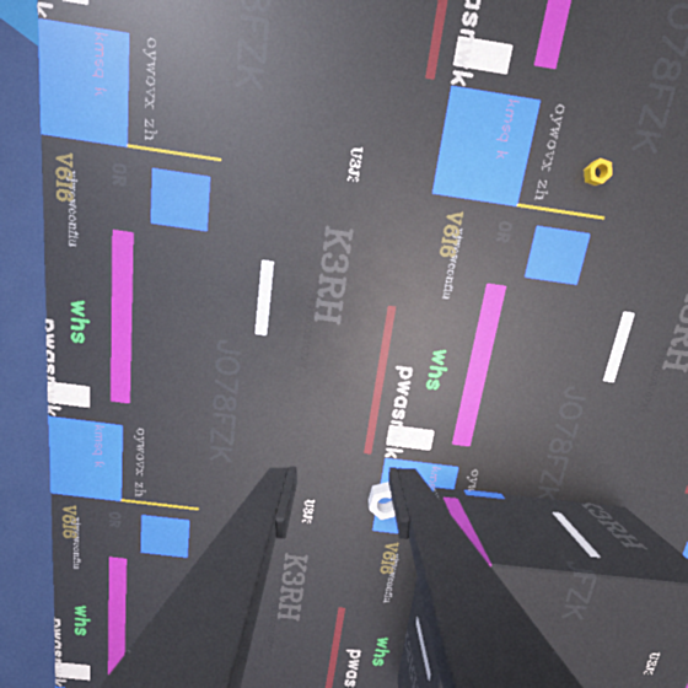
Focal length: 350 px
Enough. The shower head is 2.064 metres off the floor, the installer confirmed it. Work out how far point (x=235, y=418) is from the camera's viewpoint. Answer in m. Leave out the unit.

0.195

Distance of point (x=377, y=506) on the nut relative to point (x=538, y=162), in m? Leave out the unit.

0.198

